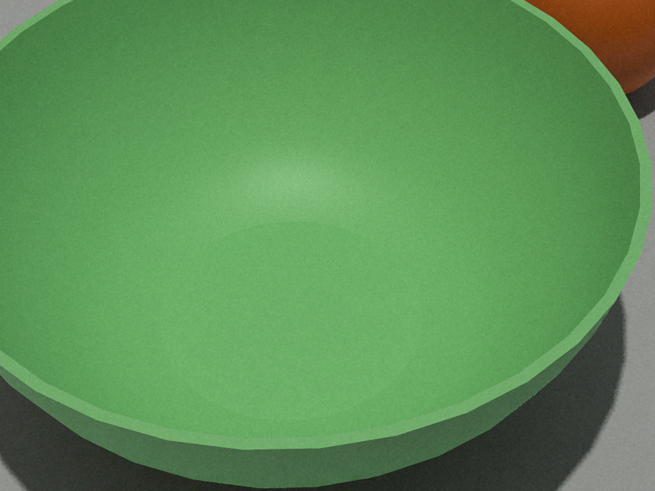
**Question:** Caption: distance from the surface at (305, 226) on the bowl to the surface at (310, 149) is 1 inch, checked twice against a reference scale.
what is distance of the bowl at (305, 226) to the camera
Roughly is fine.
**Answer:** 16 inches

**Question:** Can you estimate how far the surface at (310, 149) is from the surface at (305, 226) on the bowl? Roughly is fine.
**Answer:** 1 inch

